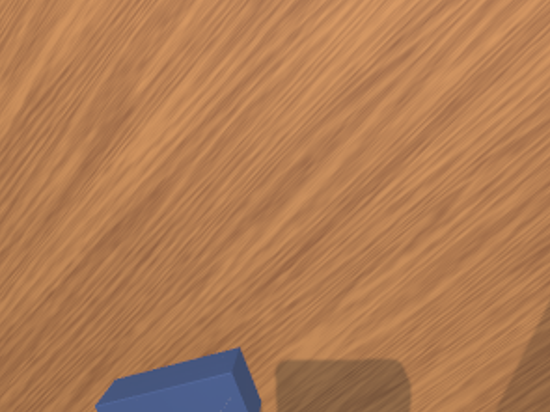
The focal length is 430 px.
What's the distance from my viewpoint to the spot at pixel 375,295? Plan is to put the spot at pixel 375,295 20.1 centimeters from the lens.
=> 21.1 centimeters
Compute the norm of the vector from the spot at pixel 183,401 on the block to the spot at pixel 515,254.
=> 17.4 centimeters
